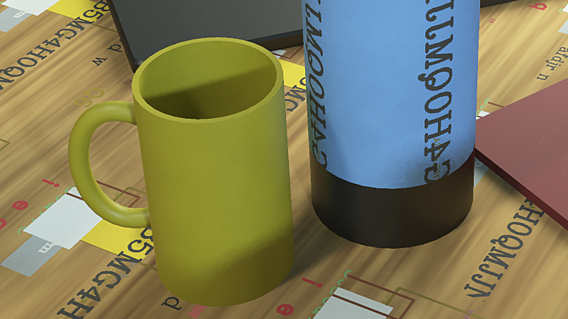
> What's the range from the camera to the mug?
596 mm
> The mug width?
106 mm
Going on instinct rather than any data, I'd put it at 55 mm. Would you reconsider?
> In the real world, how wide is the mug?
106 mm
